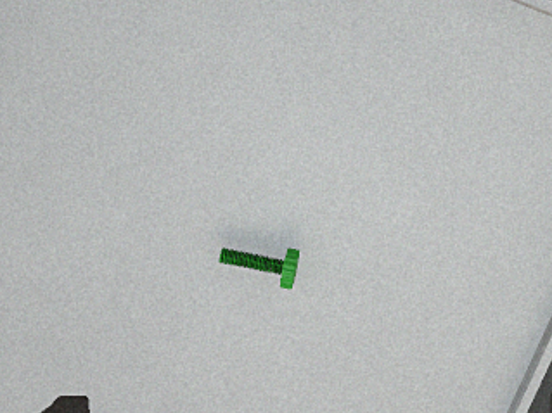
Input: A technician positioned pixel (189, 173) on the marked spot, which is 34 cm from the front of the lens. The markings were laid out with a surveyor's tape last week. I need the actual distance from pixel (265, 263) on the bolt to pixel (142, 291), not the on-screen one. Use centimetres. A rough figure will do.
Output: 6 cm.
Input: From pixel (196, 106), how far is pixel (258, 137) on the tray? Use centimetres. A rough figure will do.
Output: 3 cm.
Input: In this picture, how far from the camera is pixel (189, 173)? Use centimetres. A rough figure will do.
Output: 34 cm.
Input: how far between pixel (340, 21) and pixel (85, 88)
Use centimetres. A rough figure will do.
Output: 12 cm.
